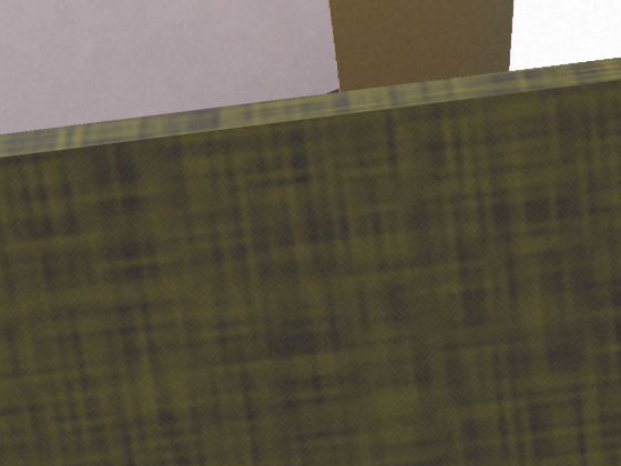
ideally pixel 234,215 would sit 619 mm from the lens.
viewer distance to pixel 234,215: 711 mm.
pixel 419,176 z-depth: 708 mm.
